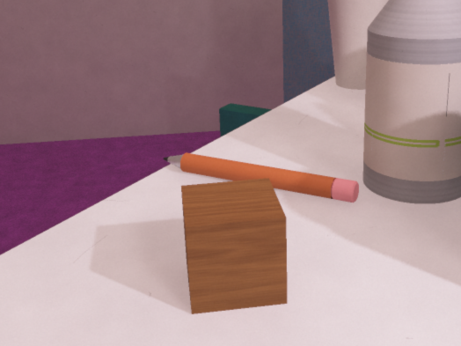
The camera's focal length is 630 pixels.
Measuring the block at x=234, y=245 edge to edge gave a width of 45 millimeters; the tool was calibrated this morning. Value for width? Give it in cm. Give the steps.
Physical size: about 4.5 cm (your figure)
No estimate is needed, so the answer is 4.5 cm.
